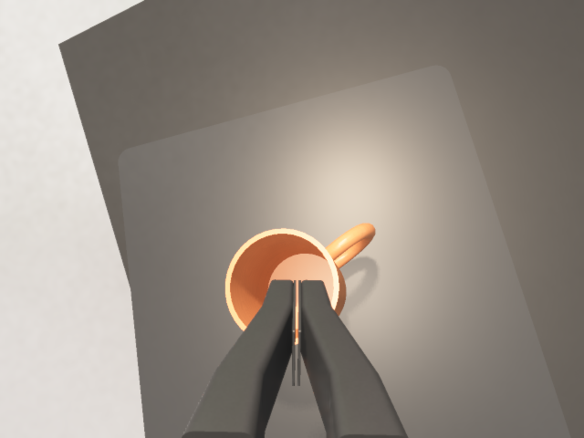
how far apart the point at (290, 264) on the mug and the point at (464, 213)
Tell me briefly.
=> approx 15 centimeters
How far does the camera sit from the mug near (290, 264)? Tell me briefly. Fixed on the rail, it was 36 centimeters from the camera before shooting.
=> From what you told me, 36 centimeters.
